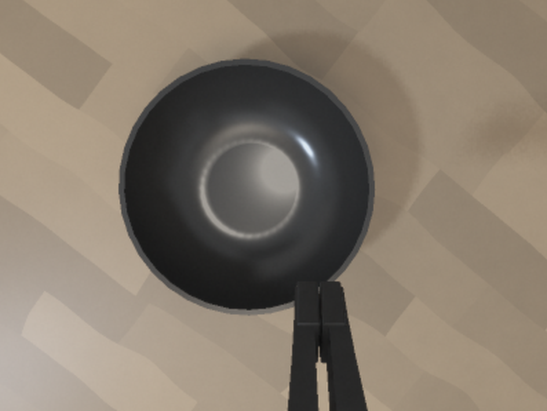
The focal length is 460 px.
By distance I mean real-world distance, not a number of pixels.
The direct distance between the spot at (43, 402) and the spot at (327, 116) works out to 253 mm.
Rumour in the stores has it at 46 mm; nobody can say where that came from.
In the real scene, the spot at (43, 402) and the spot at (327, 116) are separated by 253 mm, point to point.
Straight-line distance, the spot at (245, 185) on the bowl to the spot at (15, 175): 140 mm.
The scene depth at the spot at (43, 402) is 296 mm.
